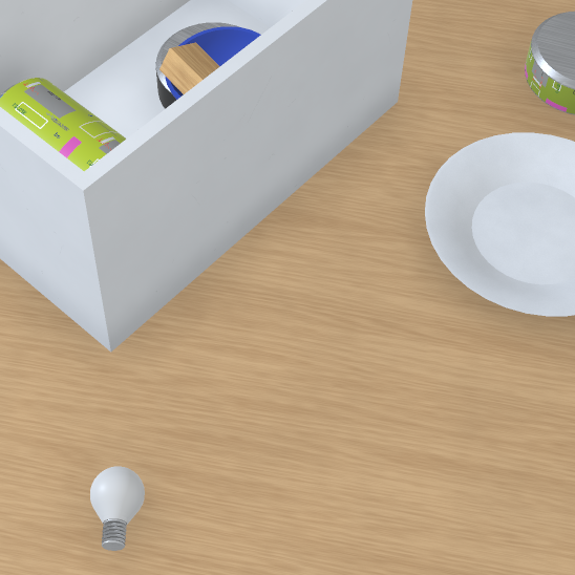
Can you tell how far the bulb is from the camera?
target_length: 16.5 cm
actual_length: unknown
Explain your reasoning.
Real span ≈ 4.7 cm
Edge pixels: (117, 467), (117, 550)
Span in pixels = 550 − 467 = 83 px
Focal length ≈ 1230 px
Depth = focal length × real span ÷ span in pixels = 1230 × 4.7 ÷ 83 = 69.7 cm
